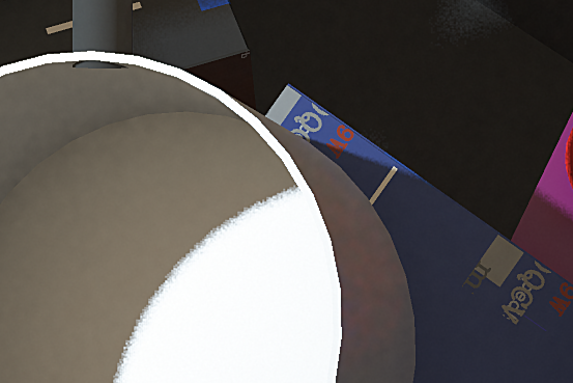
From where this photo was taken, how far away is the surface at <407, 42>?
1.62 m
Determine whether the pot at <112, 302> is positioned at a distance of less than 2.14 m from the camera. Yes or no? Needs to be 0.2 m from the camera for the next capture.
yes
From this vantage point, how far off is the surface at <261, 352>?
1.37 m
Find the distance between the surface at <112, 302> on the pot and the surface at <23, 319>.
0.04 m
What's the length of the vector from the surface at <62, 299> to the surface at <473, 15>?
0.31 m
